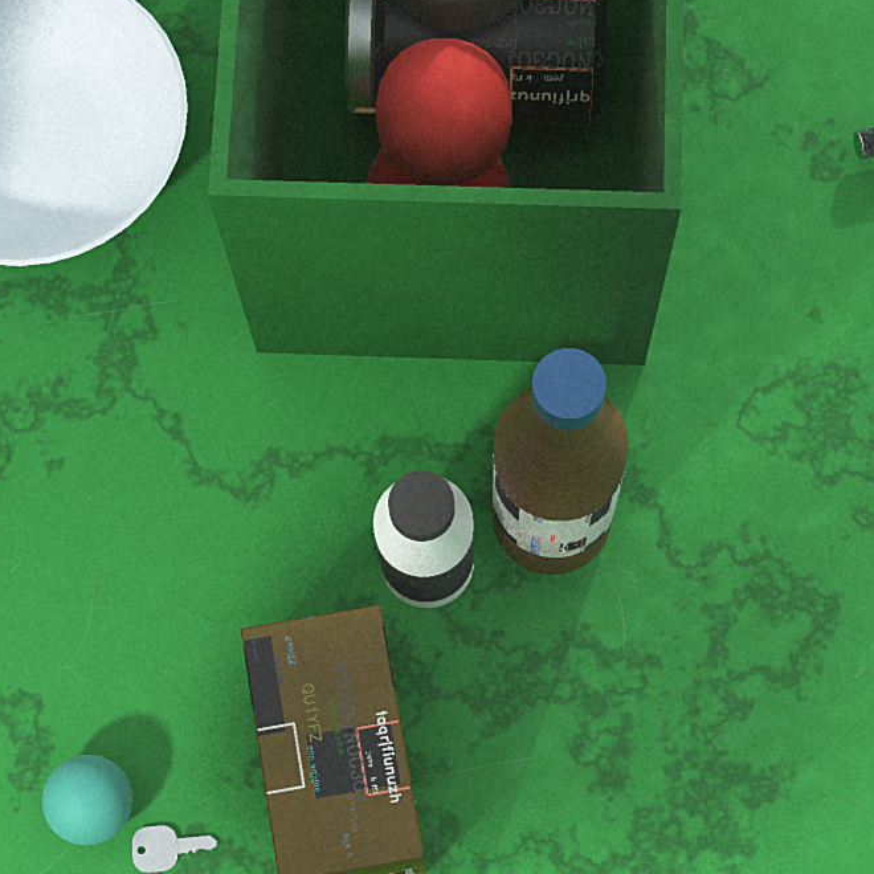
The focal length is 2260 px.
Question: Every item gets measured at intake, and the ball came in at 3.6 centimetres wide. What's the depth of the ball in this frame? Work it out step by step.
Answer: True size = 3.6 cm, as given
Endpoints: (43, 799), (131, 799)
Apparent size = 131 − 43 = 88 px
Distance from the camera = focal length × true size ÷ apparent size = 2260 × 3.6 ÷ 88 = 92.5 cm
